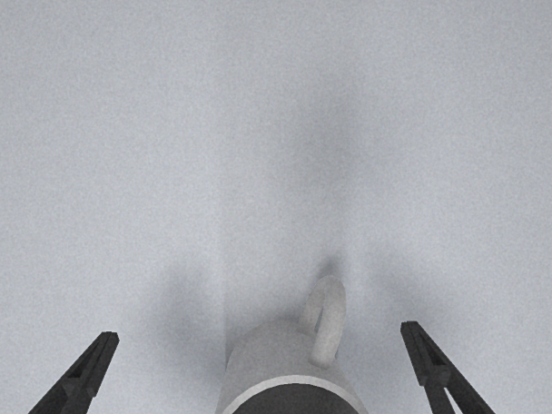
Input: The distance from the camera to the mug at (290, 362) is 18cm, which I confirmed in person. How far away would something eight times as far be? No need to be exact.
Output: 144cm.
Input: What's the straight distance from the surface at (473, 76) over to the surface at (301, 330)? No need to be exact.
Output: 22cm.
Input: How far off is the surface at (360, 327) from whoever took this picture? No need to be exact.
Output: 27cm.
